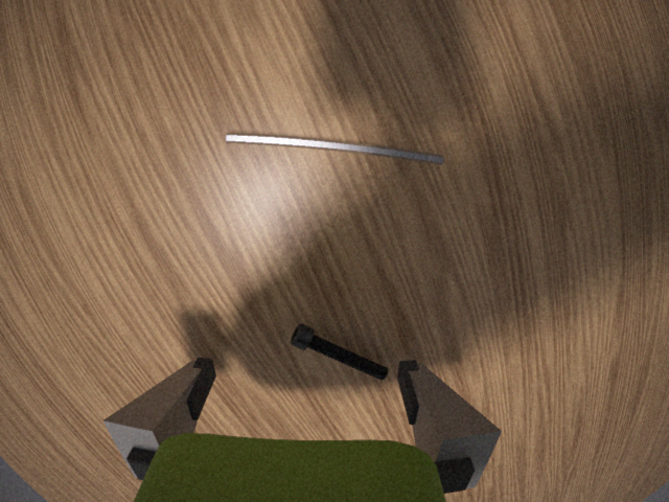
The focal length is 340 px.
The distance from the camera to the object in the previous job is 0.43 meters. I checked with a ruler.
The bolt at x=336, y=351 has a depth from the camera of 0.13 meters.
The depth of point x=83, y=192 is 0.11 meters.
